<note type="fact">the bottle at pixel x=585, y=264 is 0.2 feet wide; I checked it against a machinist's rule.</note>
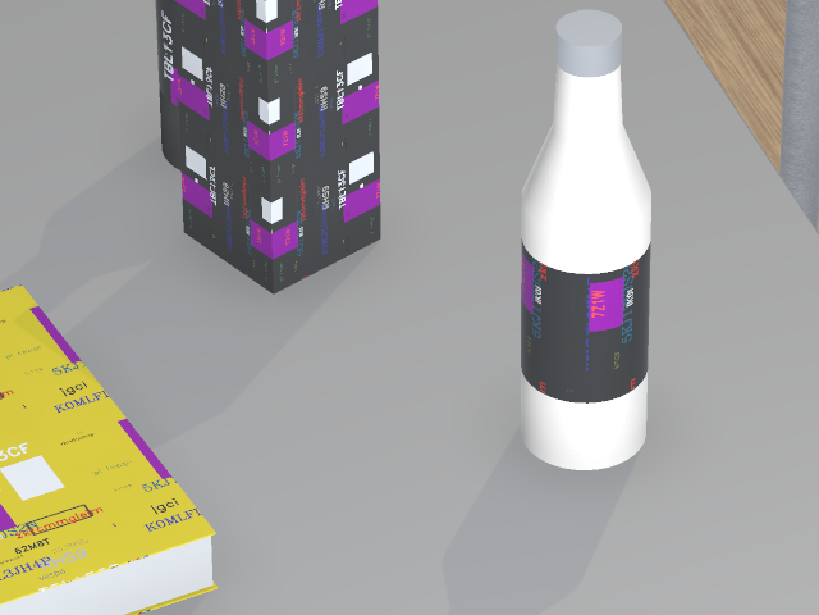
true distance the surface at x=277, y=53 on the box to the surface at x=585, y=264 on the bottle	0.7 feet
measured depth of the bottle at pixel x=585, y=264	8.4 feet
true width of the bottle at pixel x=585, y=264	0.2 feet
